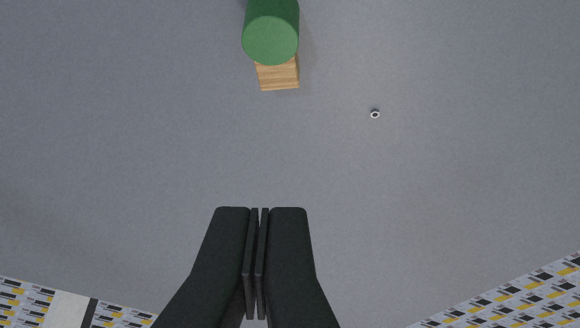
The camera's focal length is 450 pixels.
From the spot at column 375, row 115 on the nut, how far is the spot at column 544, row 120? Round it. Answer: 20 cm
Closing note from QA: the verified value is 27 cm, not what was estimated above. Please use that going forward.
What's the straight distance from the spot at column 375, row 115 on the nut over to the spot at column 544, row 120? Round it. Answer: 27 cm
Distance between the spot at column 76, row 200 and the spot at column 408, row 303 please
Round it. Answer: 88 cm
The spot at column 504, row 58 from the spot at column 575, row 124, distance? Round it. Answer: 20 cm
